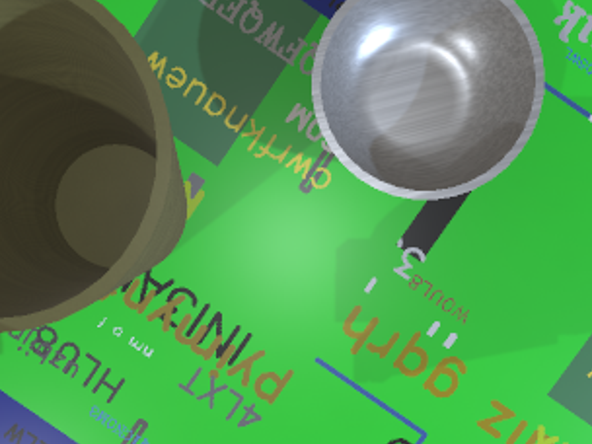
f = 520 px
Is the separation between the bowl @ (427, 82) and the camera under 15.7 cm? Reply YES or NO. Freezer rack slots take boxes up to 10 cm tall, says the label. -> NO
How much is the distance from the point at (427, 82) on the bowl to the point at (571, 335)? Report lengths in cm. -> 10.9 cm
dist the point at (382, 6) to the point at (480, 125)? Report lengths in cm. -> 5.4 cm
